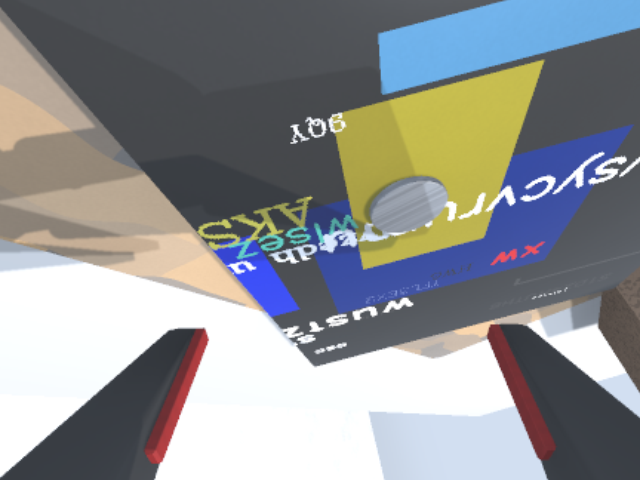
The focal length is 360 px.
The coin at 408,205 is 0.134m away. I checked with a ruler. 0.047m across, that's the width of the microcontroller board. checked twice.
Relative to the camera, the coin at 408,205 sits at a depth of 0.134m.
